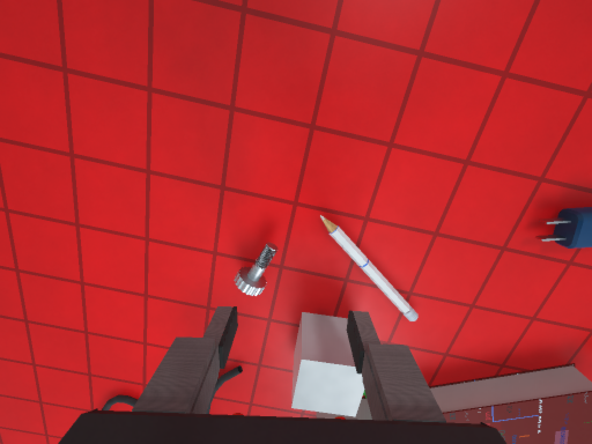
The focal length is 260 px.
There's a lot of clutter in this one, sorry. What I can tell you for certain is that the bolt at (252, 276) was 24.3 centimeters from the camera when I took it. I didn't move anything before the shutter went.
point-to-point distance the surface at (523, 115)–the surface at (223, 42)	24.7 centimeters
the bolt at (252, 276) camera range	24.3 centimeters
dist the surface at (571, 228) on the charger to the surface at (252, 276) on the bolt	28.5 centimeters
